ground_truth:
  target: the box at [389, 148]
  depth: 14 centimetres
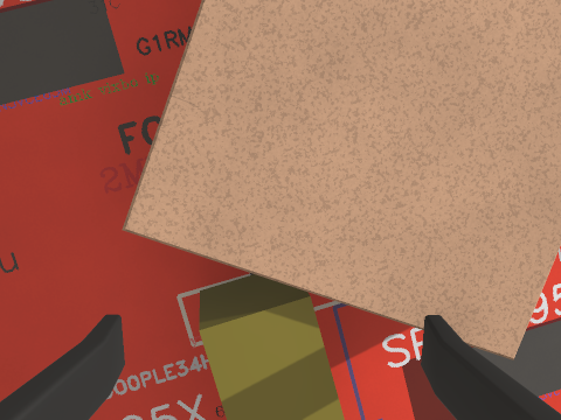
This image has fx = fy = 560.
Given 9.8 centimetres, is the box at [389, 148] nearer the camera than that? No.
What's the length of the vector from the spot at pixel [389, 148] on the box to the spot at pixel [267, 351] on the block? About 6.2 centimetres.
